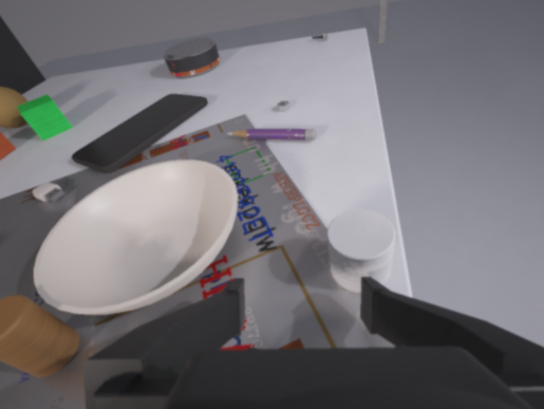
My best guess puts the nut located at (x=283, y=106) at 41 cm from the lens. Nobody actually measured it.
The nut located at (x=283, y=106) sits 33.6 cm from the camera.
